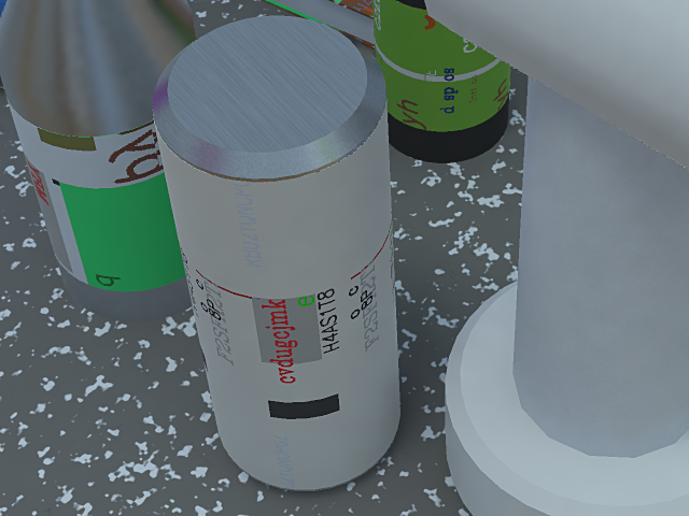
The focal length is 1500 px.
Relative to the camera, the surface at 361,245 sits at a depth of 35.2 cm.
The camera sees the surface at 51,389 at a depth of 45.1 cm.
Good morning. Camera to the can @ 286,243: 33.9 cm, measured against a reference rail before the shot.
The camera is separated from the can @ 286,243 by 33.9 cm.
